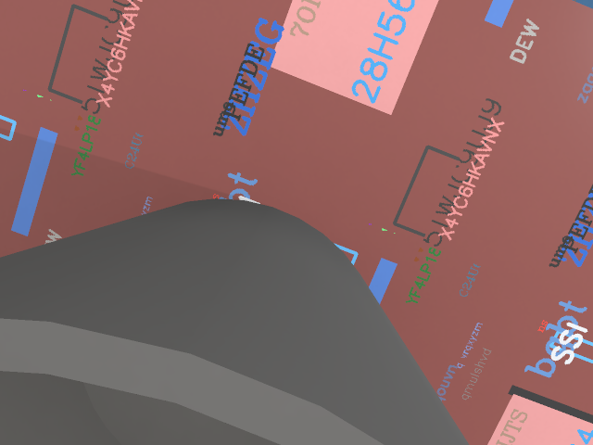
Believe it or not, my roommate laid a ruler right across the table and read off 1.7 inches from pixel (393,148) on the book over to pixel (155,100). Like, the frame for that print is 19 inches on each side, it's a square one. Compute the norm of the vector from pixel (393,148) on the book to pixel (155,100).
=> 1.7 inches.
